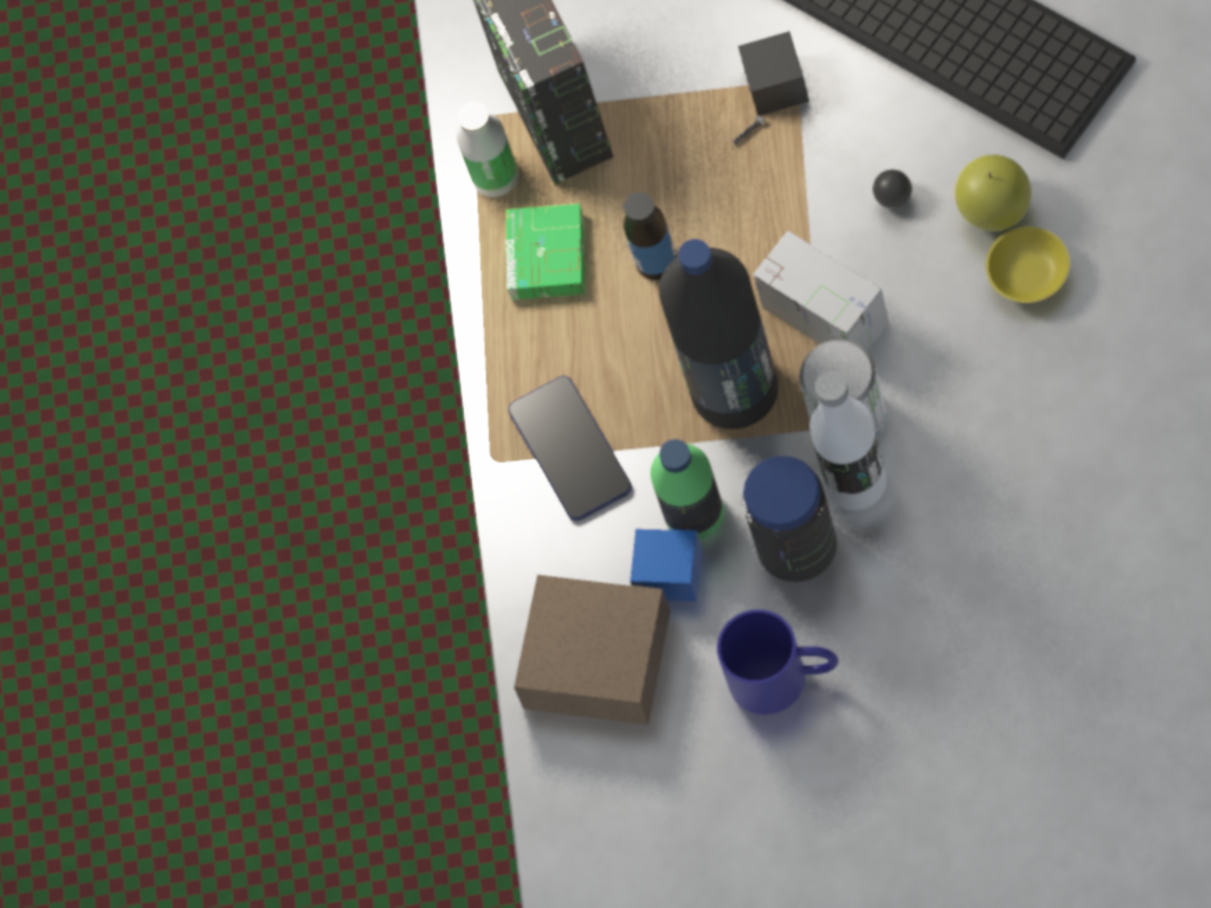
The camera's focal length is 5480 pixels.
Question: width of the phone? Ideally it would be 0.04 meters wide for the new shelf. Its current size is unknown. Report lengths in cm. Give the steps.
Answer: Distance ≈ 540.3 cm
Endpoints: (538, 466), (600, 431)
Apparent size = √((600 - 538)² + (466 - 431)²) = 71 px
True size = distance × apparent size / focal length = 540.3 × 71 / 5480 = 7.0 cm
